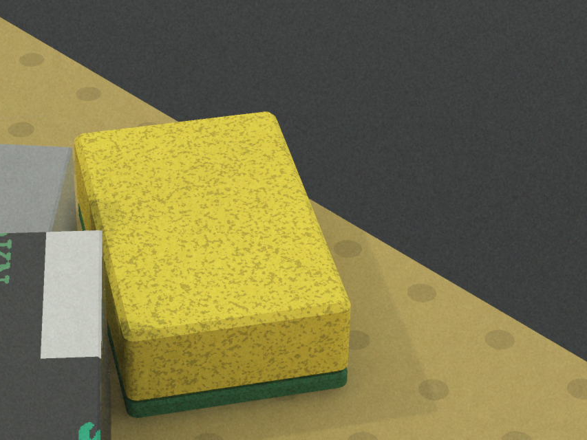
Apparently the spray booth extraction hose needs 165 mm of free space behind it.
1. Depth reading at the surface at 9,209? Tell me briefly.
The surface at 9,209 is at a depth of 552 mm.
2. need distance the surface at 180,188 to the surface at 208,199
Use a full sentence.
The direct distance between the surface at 180,188 and the surface at 208,199 works out to 10 mm.
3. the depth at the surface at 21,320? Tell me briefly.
The surface at 21,320 sits 494 mm from the camera.
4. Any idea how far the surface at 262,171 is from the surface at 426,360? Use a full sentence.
The surface at 262,171 and the surface at 426,360 are 80 mm apart.
